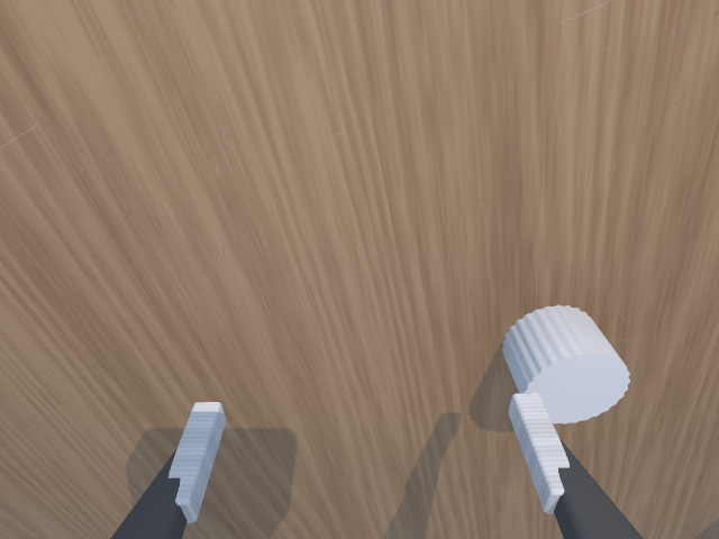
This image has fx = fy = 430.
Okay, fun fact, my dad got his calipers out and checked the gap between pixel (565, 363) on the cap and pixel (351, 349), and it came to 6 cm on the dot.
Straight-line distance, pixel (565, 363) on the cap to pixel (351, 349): 6 cm.
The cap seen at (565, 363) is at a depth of 11 cm.
